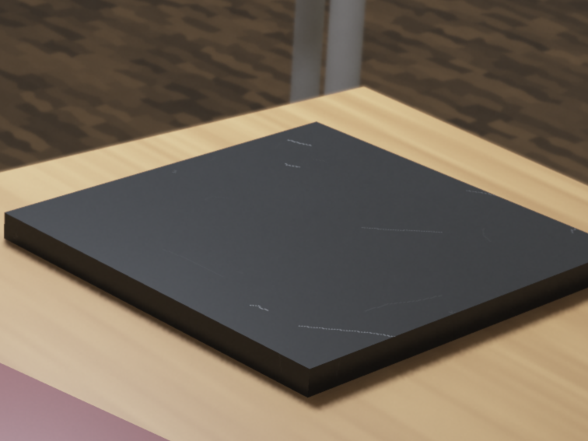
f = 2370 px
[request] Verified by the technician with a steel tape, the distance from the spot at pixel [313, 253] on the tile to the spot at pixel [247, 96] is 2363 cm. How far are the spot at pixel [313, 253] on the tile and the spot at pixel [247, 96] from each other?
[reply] That 2363 cm doesn't fit this picture. I'd estimate 2363 mm.
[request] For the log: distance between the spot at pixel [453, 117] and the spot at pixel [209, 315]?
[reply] 2370 mm.
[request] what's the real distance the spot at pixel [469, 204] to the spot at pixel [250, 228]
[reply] 48 mm.
